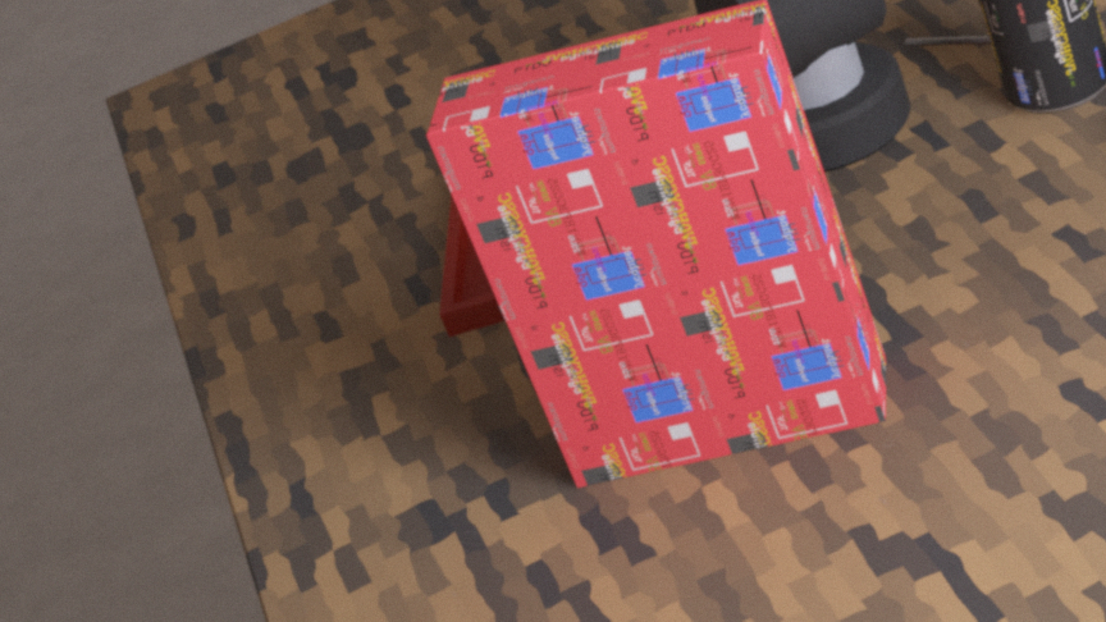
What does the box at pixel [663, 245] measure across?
That'd be about 170 millimetres.

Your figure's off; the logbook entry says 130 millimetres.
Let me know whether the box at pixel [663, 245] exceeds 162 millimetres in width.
no

